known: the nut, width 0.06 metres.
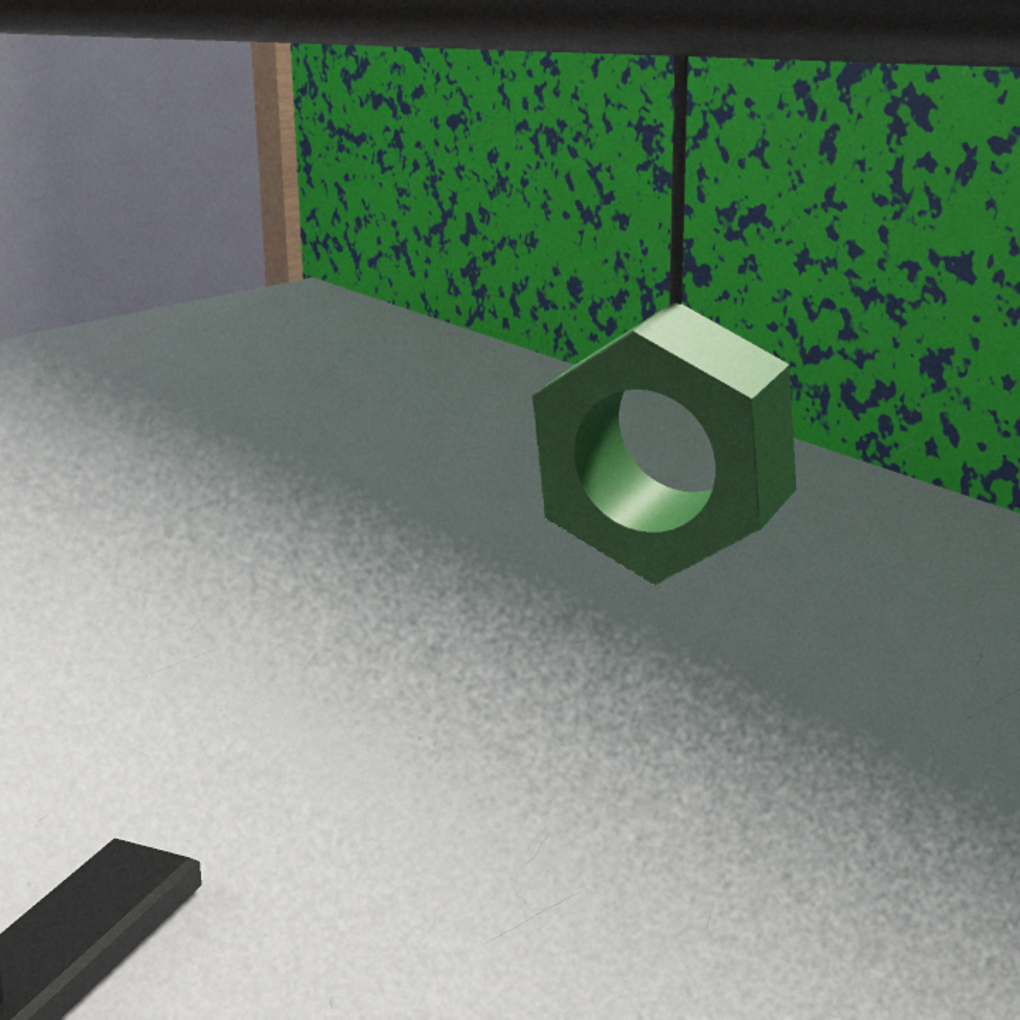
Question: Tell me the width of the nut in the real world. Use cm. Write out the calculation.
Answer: Actual size ≈ 6.0 cm (from the question)
There's nothing to calculate: the width is 6.0 cm.
